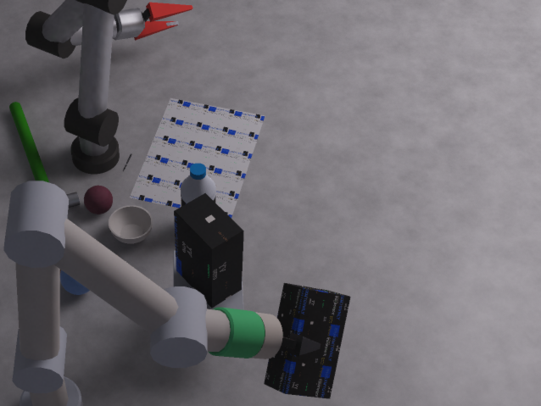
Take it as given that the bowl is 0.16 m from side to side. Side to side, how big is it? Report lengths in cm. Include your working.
True size = 16.0 cm (as stated)
So the width is 16.0 cm.
